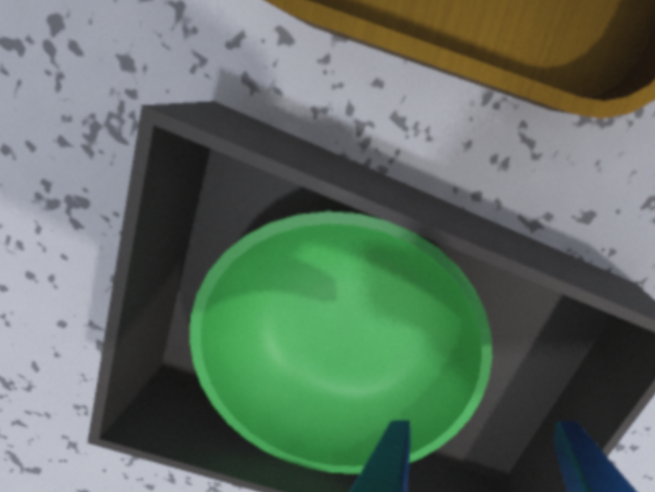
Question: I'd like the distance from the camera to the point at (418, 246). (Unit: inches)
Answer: 4.9 inches.

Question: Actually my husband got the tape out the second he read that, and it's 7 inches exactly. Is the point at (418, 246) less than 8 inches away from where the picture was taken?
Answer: Yep.

